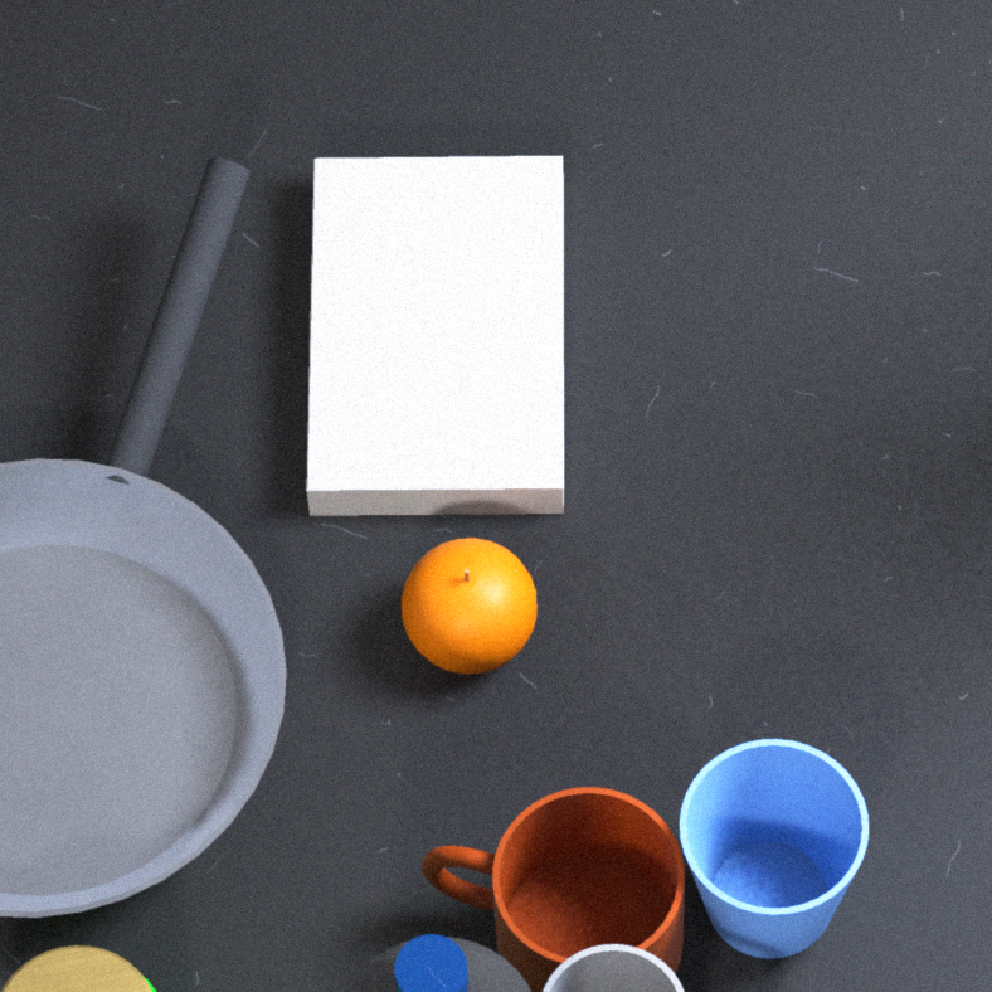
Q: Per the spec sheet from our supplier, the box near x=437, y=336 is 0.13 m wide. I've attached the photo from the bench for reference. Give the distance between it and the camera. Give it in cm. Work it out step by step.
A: Physical size ≈ 13.0 cm (from the question)
Edges: (310, 336), (563, 336)
Size in pixels = 563 - 310 = 253 px
Focal length ≈ 5110 px
Depth = focal length × physical size / size in pixels = 5110 × 13.0 / 253 = 262.6 cm
